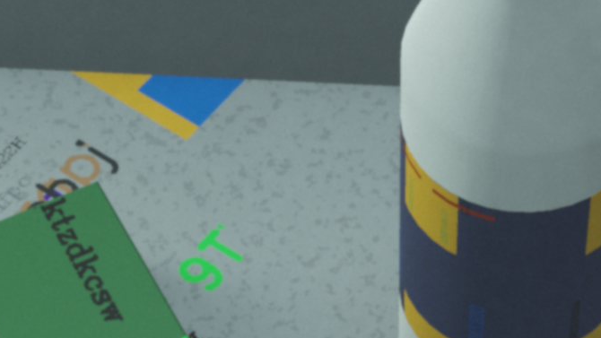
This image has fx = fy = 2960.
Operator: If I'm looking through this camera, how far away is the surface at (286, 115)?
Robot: about 88 centimetres
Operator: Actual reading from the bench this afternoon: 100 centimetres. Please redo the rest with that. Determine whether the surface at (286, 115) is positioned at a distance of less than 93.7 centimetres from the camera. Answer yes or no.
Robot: no
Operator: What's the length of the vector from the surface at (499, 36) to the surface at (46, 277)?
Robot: about 20 centimetres
